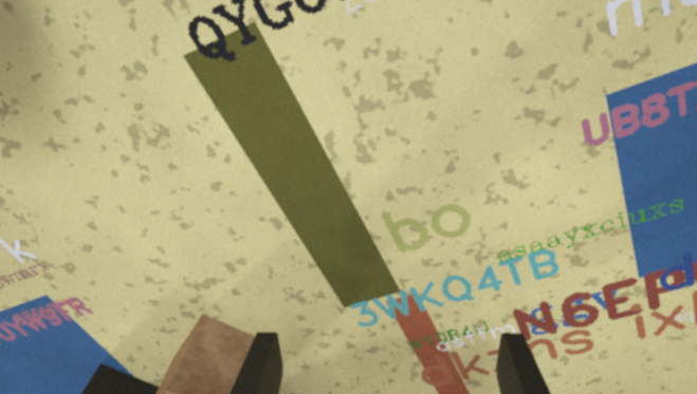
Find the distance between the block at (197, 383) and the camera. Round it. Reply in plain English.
It's about 15 cm away.

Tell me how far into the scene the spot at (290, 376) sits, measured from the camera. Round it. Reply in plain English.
Estimated at 18 cm.

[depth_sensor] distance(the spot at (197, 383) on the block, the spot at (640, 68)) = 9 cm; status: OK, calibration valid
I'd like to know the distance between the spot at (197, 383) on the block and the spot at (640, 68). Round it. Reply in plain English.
It's 9 cm, as stated.

